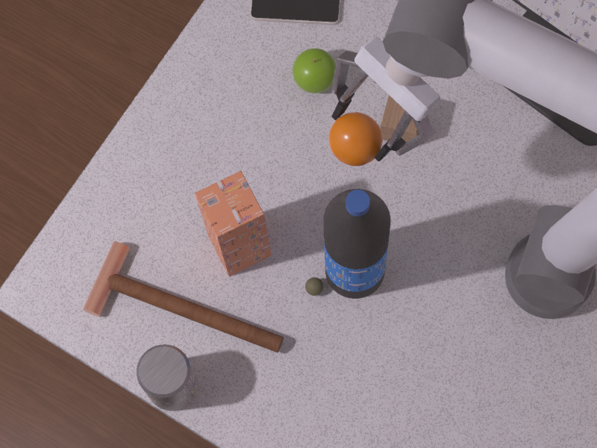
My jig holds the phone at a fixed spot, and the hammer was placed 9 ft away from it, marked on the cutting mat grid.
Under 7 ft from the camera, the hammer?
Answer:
No
